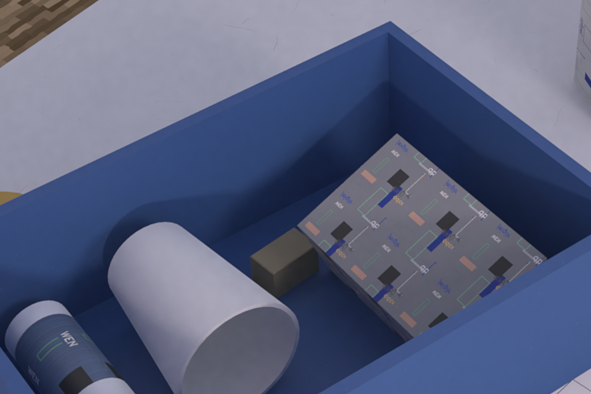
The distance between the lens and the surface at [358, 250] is 38.1 inches.
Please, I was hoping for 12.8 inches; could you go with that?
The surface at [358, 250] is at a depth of 38.1 inches.
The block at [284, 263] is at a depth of 40 inches.
